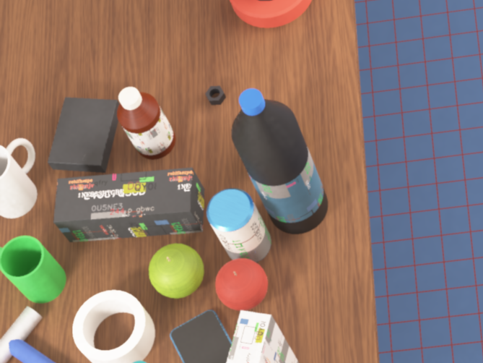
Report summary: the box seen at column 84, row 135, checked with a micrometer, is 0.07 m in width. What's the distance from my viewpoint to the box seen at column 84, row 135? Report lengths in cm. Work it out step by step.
Physical span = 7.0 cm, as given
Opposite edges: (57, 127), (113, 141)
Span in the image = sqrt((113 - 57)**2 + (141 - 127)**2) = 58 px
Focal length ~ 1390 px
Depth = focal length * physical span / span in the image = 1390 * 7.0 / 58 = 167.8 cm
